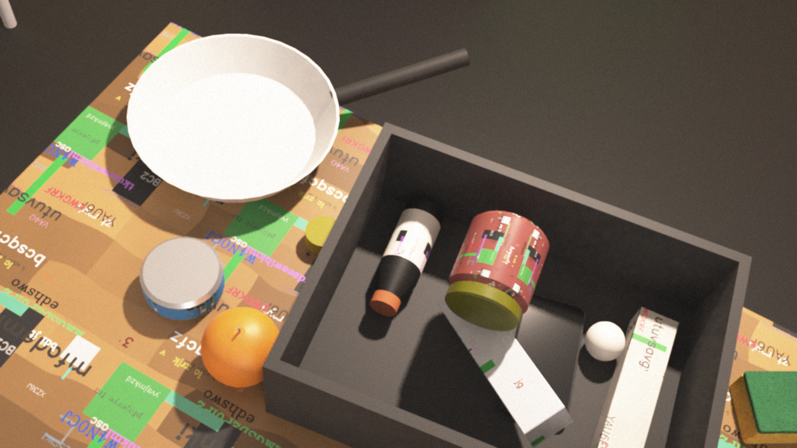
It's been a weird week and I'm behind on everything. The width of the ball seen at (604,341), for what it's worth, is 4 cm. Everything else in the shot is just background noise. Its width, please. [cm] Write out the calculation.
Physical size = 4.0 cm, as given
No estimate is needed, so the answer is 4.0 cm.
